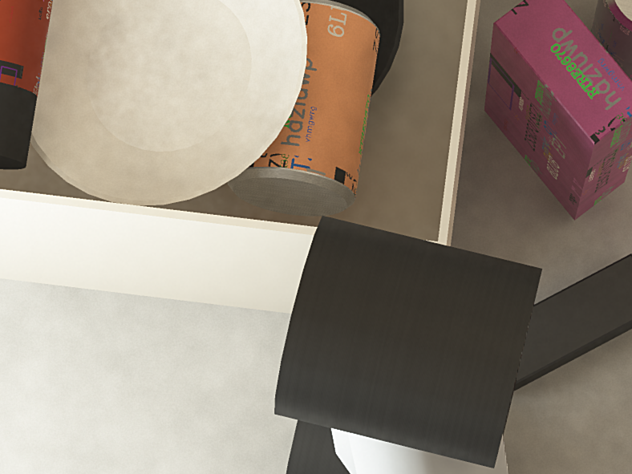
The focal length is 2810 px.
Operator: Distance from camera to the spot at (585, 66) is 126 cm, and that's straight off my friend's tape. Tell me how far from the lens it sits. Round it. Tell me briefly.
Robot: Depth: 126 cm.
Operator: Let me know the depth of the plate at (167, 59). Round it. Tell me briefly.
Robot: Depth: 133 cm.
